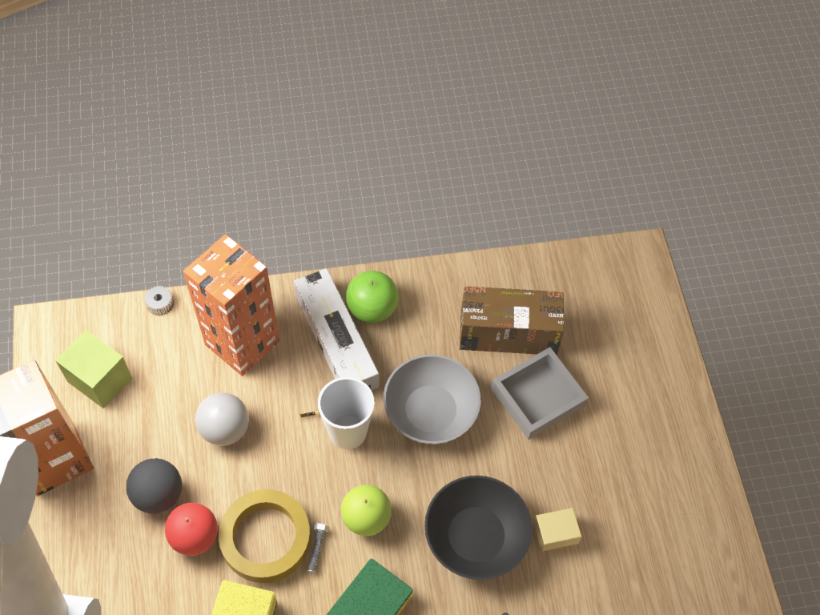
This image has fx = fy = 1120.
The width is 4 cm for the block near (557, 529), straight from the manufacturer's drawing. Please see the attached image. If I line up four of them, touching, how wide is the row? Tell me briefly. It works out to 16 cm.
